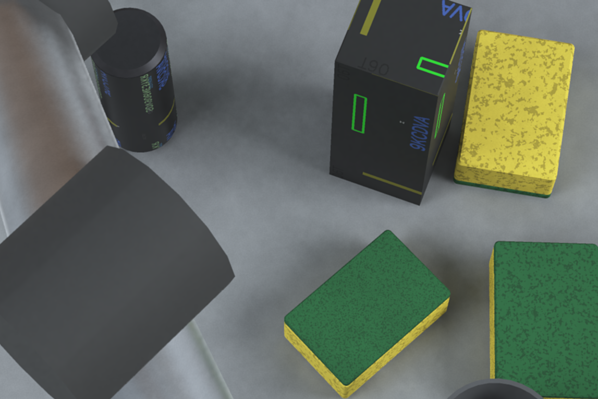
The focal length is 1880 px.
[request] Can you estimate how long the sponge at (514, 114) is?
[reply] 0.11 metres
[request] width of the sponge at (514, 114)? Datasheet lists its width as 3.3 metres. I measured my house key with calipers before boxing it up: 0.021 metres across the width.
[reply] It looks closer to 0.07 metres, so I'd double-check that 3.3 metres.
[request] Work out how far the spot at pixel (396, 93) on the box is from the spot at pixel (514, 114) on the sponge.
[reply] 0.17 metres
